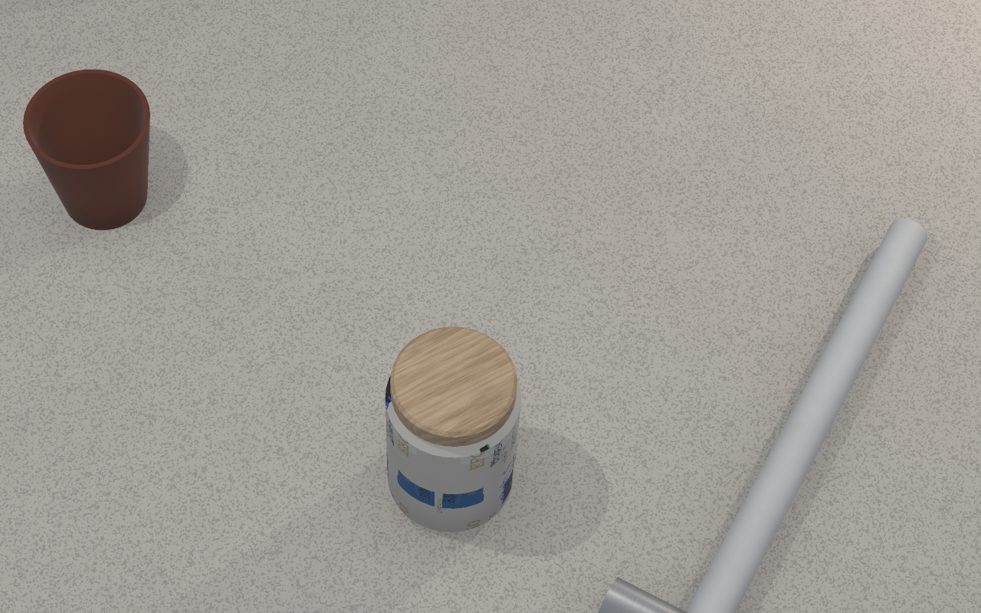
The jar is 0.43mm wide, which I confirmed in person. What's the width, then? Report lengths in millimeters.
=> It looks closer to 72mm, so I'd double-check that 0.43mm.
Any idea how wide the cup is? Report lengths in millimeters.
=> roughly 72mm
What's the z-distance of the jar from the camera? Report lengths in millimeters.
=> roughly 992mm
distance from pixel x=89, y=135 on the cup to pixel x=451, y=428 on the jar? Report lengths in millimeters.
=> roughly 359mm
